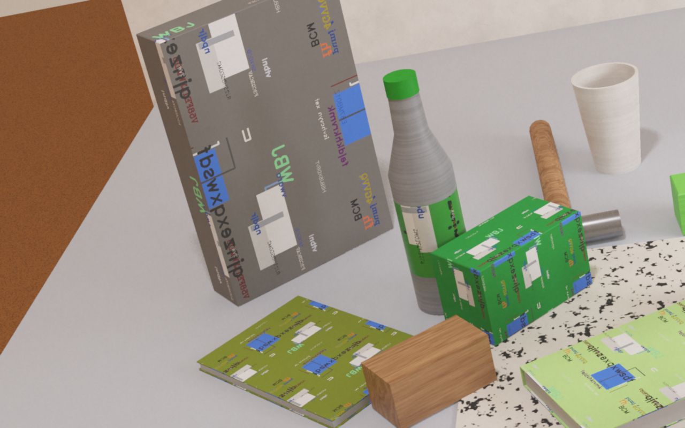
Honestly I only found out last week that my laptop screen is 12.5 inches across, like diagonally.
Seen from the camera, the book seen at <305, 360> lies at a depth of 49.3 inches.
